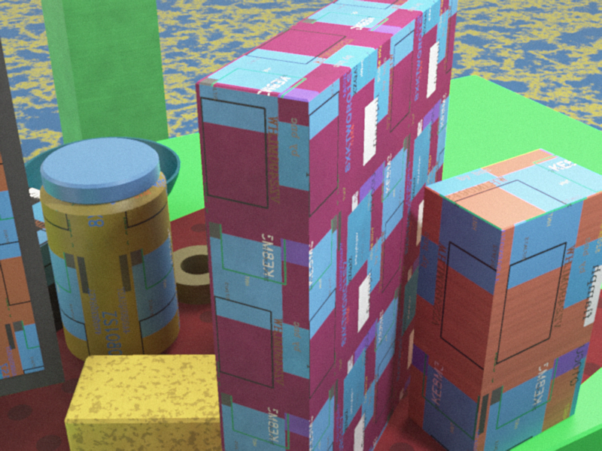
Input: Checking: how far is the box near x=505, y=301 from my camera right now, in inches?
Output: 18
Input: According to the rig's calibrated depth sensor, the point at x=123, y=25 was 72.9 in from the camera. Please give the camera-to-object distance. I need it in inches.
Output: 72.9
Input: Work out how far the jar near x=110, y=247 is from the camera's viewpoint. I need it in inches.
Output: 21.8
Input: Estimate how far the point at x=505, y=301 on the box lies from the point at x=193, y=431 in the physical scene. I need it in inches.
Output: 8
